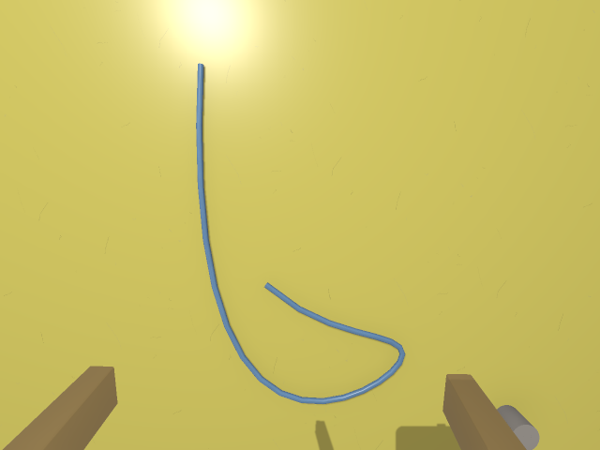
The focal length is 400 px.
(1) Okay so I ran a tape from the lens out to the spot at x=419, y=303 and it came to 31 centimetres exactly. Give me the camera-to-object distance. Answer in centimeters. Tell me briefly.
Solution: Measured from the camera, the spot at x=419, y=303 is 31 centimetres away.
